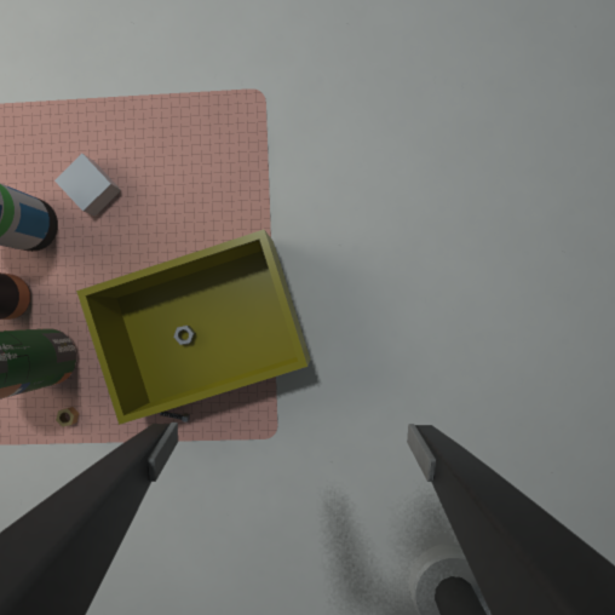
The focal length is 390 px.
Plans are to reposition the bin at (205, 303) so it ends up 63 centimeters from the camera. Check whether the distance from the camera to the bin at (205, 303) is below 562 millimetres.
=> yes
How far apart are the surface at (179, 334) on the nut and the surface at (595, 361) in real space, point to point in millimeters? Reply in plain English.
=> That's roughly 464 millimetres.
